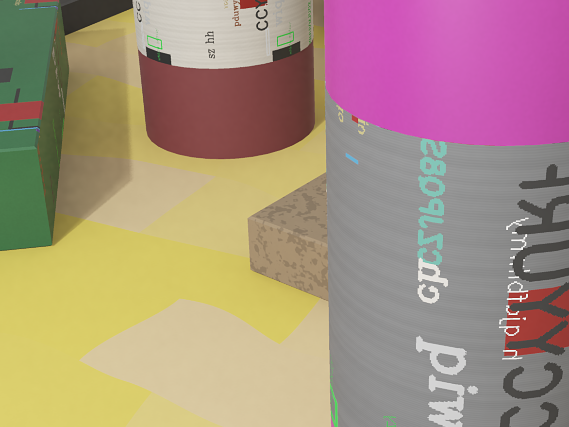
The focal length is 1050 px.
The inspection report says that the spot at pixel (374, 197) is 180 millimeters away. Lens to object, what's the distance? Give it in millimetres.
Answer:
180
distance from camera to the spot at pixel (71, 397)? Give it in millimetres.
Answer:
298
